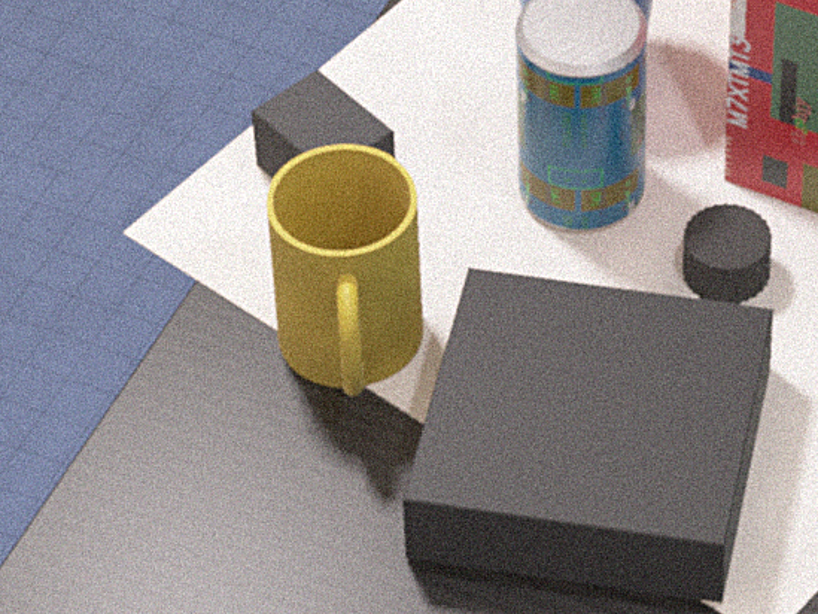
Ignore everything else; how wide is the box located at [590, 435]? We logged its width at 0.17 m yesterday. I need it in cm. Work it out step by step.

True size ~ 17.0 cm (as stated)
So the width is 17.0 cm.
